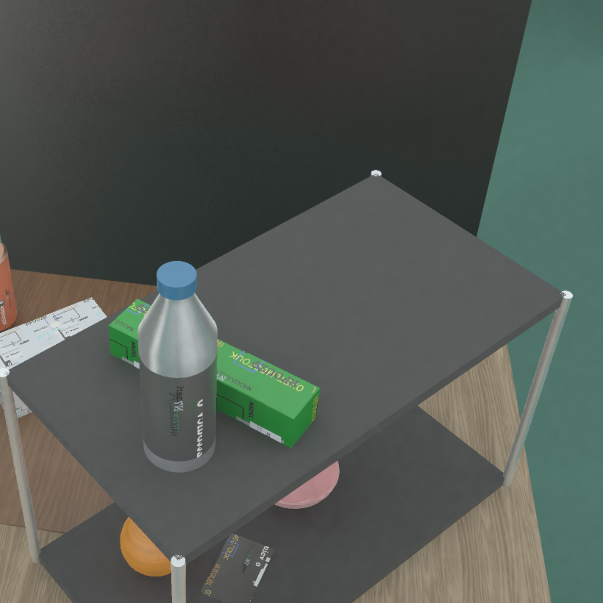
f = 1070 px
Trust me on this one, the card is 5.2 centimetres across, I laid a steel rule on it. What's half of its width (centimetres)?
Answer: That comes to 2.6 centimetres.
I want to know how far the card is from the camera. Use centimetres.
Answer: The camera is 118.2 centimetres from the card.
